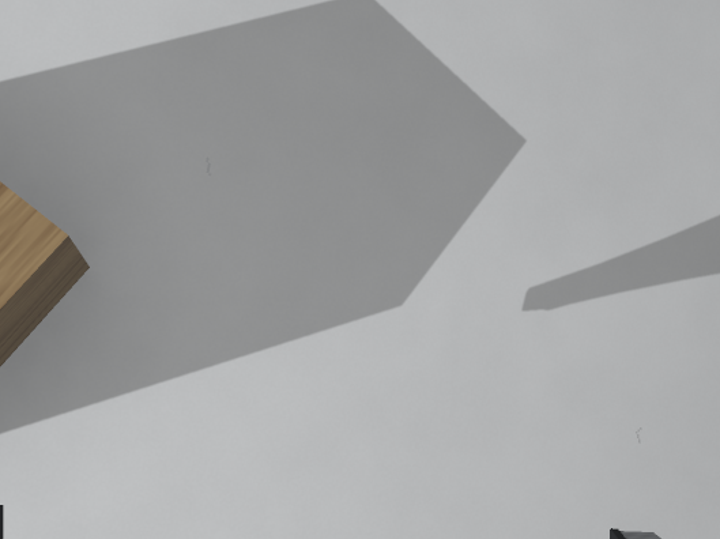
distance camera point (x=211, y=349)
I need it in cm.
Approx. 20.5 cm.
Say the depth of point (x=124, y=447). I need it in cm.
Approx. 19.7 cm.
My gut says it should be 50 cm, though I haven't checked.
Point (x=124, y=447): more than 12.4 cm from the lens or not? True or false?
True.
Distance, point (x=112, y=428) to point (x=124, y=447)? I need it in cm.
Approx. 0.6 cm.
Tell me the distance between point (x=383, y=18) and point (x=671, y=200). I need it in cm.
Approx. 10.7 cm.
